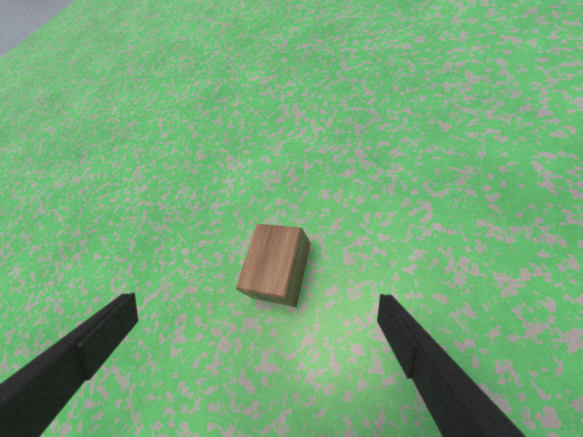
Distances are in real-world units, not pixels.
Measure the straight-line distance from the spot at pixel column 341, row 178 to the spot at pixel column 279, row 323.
12.5 centimeters

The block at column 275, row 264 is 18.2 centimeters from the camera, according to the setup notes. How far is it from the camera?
18.2 centimeters

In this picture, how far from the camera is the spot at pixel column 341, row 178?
23.5 centimeters

